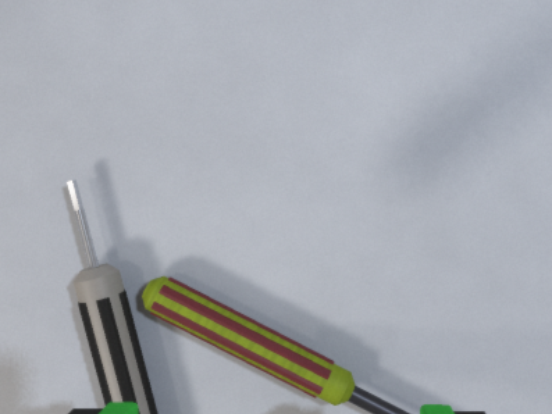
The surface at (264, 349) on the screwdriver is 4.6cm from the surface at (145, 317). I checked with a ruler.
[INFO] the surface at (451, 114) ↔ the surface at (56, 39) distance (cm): 13.6
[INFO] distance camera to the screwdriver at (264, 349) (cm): 22.8
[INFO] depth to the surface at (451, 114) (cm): 22.6
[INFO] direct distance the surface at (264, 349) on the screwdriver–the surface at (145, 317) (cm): 4.6
